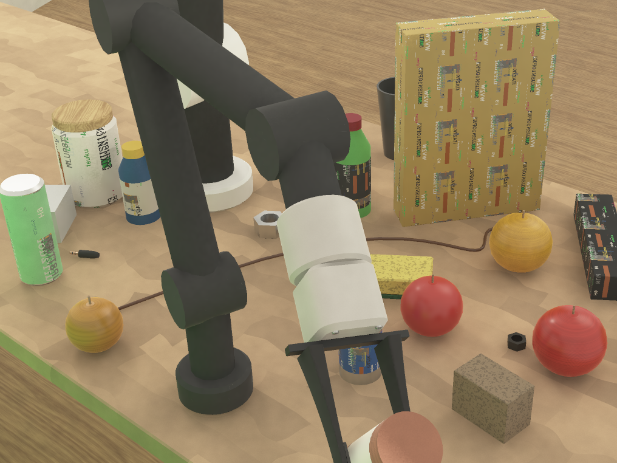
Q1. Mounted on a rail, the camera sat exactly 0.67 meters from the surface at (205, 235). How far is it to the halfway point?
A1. 0.335 meters

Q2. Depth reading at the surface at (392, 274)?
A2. About 0.839 meters

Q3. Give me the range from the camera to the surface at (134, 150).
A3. About 0.94 meters

